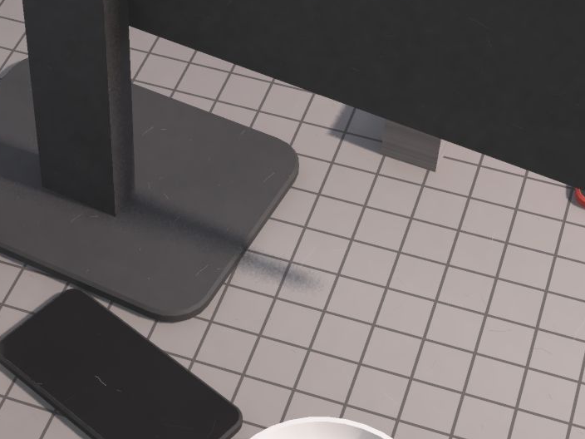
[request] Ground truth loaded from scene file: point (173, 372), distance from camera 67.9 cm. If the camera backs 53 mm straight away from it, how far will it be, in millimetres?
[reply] That would be 732 mm.
